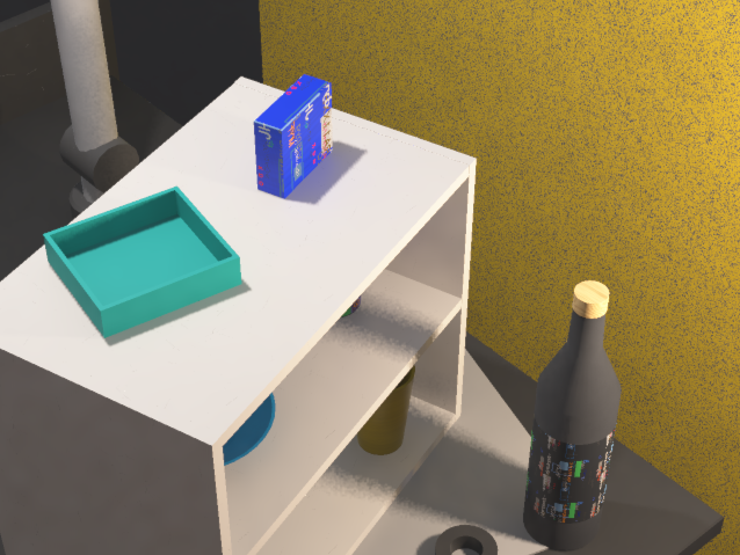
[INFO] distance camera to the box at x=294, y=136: 4.5 feet.
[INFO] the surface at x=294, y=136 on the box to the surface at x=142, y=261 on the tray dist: 0.6 feet.
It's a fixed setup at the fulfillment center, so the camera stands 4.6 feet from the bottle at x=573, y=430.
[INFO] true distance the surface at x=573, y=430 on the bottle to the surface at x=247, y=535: 1 foot.
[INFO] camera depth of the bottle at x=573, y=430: 4.6 feet.
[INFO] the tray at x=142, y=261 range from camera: 4.3 feet.
